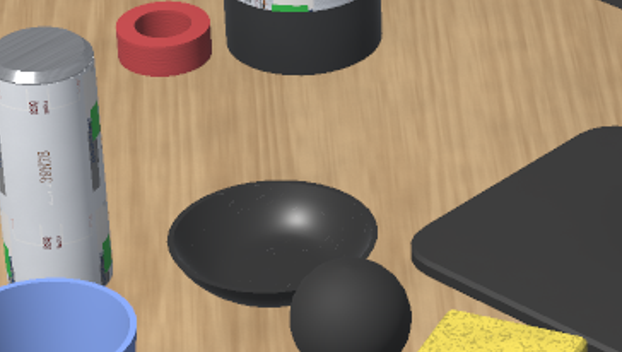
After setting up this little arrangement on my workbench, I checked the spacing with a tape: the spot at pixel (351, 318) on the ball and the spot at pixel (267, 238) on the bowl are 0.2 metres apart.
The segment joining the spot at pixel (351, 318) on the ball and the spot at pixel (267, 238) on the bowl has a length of 0.2 metres.
